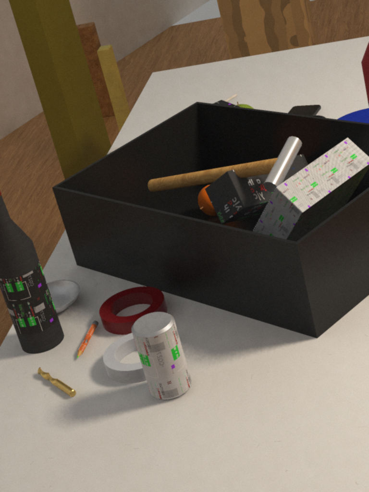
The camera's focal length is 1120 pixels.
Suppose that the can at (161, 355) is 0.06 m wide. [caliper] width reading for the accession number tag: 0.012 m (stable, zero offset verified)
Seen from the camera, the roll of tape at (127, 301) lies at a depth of 1.83 m.
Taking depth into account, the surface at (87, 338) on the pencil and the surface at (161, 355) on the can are 0.26 m apart.
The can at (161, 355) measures 0.06 m across.
